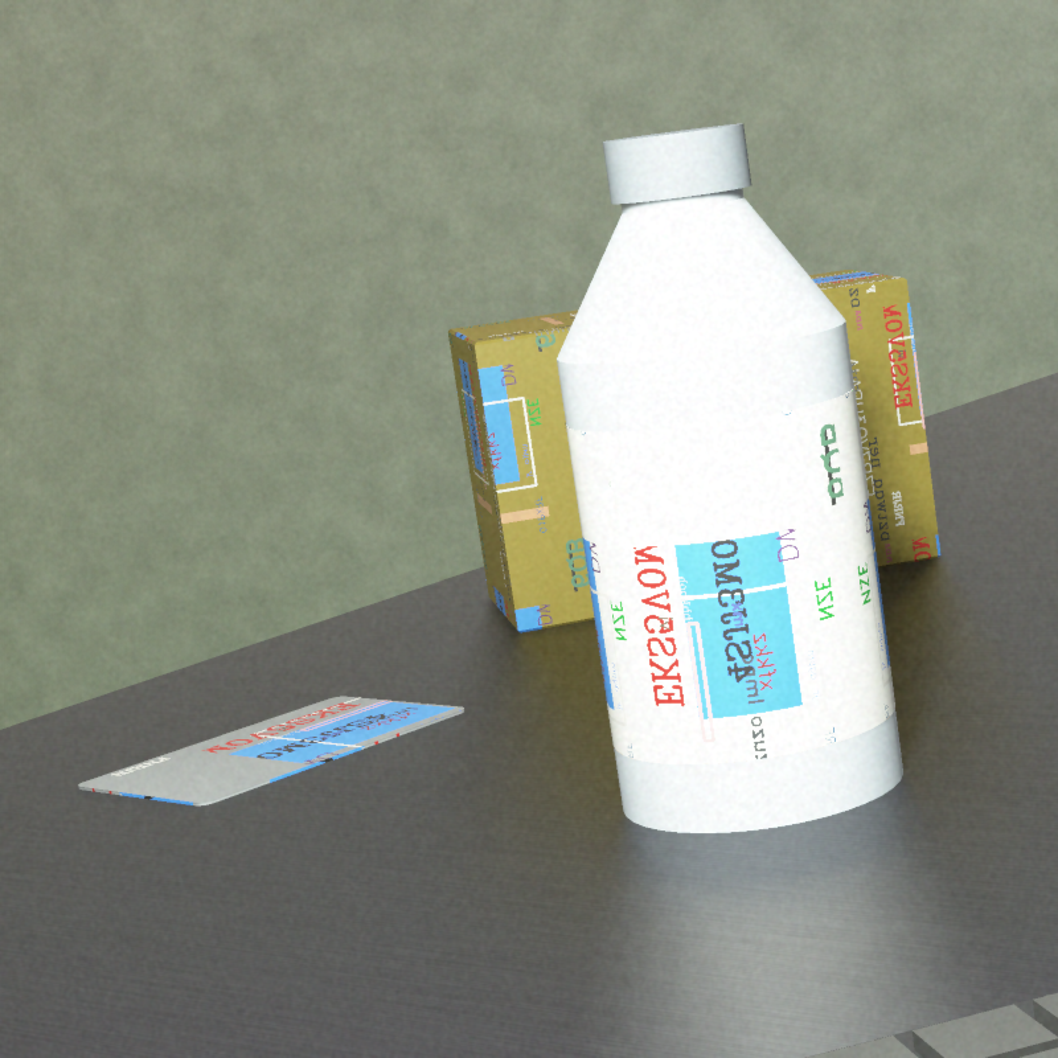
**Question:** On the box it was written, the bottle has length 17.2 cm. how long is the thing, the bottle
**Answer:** 17.2 cm

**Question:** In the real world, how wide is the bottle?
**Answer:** about 7.2 cm

